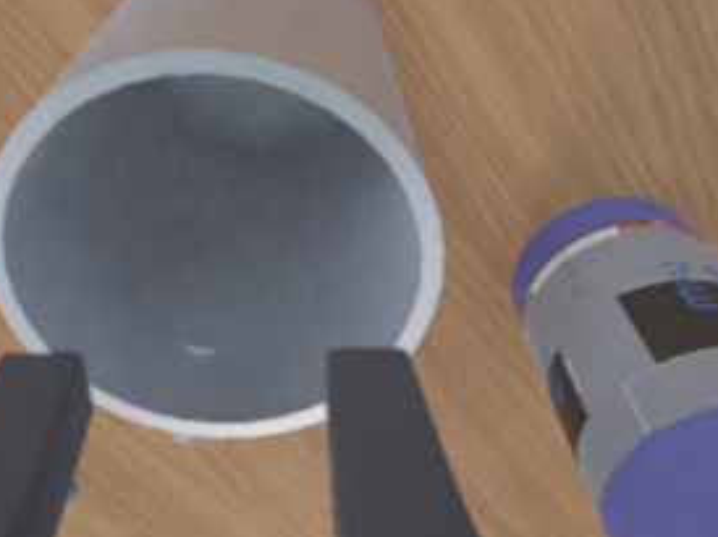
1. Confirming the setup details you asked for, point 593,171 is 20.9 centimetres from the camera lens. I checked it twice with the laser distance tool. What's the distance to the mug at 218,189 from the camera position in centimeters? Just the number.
17.4
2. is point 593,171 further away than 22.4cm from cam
no
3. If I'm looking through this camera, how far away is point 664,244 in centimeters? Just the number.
19.2
